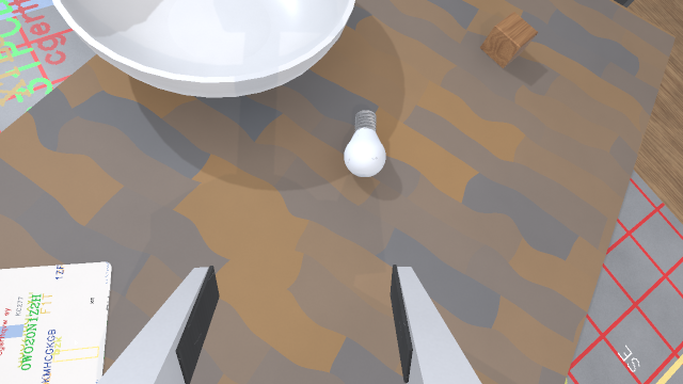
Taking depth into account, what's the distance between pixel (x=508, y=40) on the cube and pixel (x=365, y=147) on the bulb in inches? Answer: 5.1 inches.
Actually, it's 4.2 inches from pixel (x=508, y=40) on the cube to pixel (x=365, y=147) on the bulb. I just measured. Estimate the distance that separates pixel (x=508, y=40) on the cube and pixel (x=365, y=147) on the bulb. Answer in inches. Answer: 4.2 inches.
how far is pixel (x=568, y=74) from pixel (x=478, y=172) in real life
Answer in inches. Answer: 3.7 inches.
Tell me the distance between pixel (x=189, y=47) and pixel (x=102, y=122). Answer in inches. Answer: 2.1 inches.
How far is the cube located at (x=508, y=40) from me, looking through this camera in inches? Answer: 8.4 inches.
